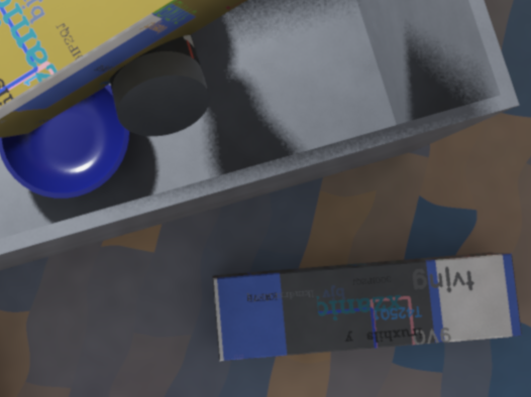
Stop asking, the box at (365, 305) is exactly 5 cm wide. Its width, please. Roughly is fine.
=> 5 cm
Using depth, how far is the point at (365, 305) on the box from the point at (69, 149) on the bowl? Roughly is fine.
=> 21 cm
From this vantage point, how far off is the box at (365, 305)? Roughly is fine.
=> 45 cm
